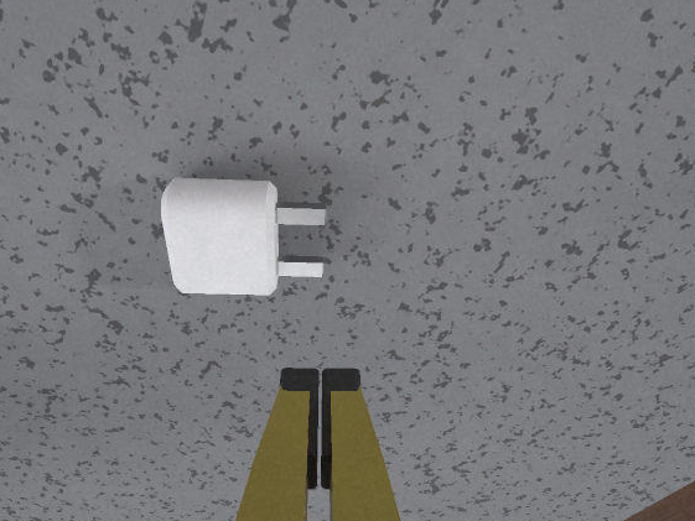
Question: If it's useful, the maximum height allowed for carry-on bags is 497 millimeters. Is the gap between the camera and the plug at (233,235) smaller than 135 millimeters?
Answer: no

